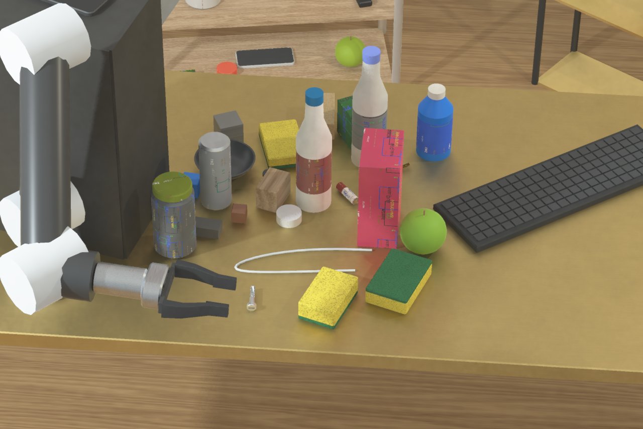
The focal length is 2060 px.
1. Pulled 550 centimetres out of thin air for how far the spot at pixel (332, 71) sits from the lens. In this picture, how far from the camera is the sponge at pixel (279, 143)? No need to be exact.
358 centimetres.
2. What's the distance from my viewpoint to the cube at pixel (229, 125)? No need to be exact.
360 centimetres.
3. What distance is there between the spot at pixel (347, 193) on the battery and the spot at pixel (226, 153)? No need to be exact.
23 centimetres.
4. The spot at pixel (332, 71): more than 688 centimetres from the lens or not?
Nope.
